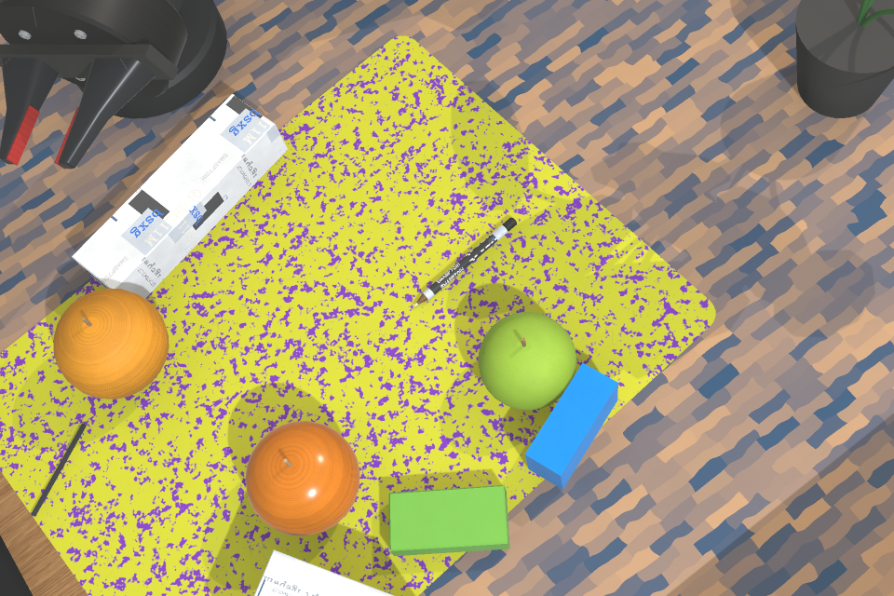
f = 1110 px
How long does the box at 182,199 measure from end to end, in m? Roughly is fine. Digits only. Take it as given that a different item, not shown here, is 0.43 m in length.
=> 0.17
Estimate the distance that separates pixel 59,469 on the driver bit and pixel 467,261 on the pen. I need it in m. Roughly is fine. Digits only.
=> 0.33
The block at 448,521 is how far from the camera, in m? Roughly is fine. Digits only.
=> 0.72
